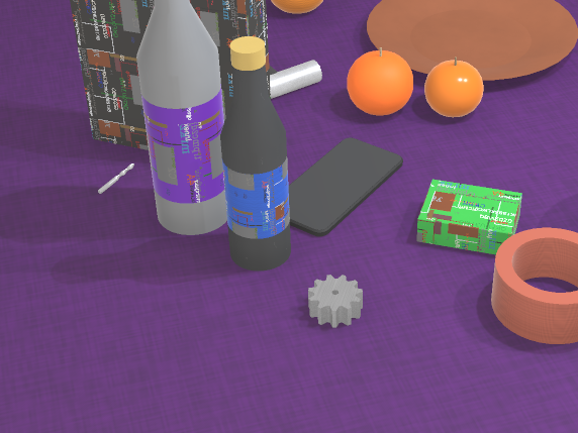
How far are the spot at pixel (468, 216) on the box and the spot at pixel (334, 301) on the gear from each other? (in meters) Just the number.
0.171
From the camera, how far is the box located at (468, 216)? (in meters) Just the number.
1.111
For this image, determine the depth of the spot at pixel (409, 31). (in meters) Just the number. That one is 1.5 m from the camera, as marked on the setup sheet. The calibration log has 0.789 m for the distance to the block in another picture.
1.5
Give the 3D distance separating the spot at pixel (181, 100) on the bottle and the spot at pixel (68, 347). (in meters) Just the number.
0.254
